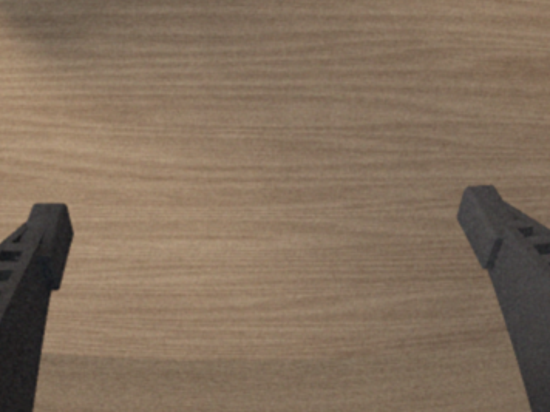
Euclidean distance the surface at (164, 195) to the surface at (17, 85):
12 cm
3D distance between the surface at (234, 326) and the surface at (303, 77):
23.8 cm
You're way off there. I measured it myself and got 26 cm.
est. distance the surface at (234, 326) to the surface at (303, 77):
26 cm
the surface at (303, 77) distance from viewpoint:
34.5 cm
